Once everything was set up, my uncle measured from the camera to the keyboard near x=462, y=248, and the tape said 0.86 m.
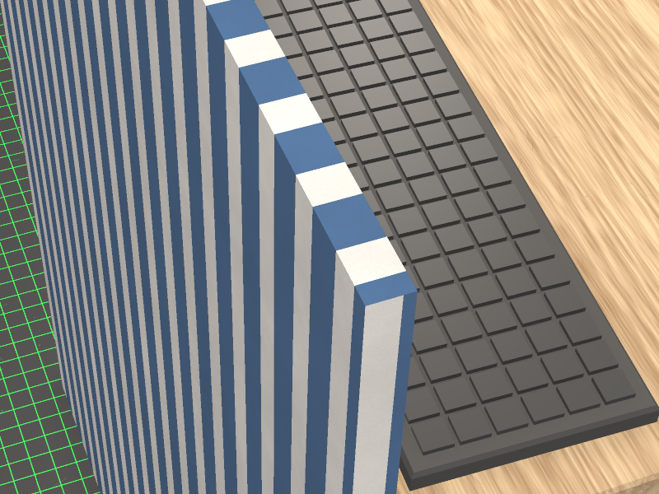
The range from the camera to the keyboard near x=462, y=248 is 0.86 m.
